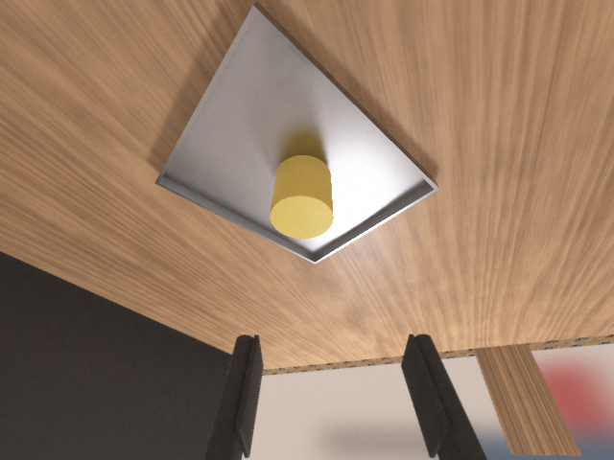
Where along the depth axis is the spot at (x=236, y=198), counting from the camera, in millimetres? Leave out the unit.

280

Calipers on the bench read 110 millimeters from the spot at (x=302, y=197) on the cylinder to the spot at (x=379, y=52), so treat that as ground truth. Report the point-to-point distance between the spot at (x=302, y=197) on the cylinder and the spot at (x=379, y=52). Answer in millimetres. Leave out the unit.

110

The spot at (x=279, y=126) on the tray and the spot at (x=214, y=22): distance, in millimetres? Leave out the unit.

77

